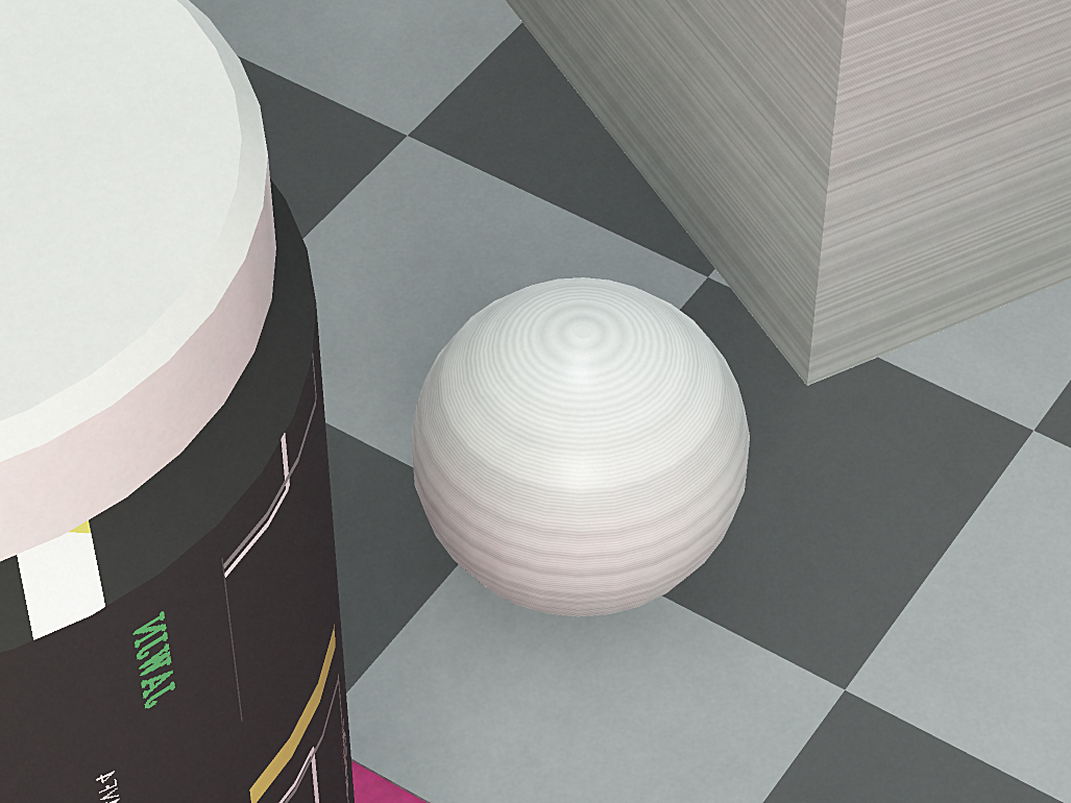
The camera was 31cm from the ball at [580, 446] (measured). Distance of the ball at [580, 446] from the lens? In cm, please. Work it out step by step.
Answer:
Depth ≈ 31.0 cm (given)
Answer: 31.0 cm
